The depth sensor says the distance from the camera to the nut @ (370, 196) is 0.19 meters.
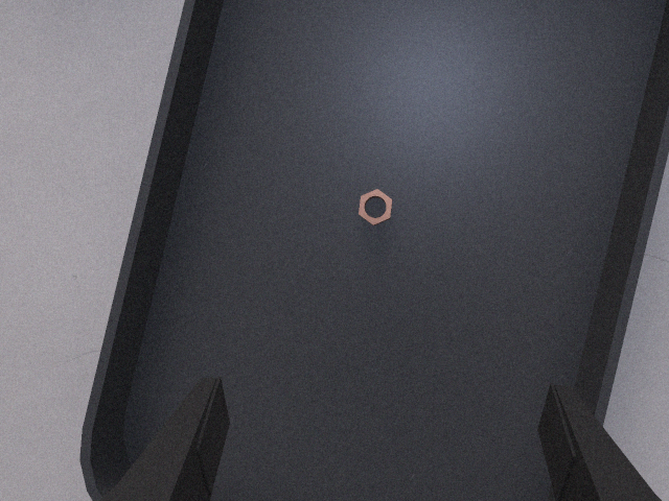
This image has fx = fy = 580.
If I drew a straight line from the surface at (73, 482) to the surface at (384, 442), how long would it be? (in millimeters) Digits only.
110
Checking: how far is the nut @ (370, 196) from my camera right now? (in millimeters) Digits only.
190
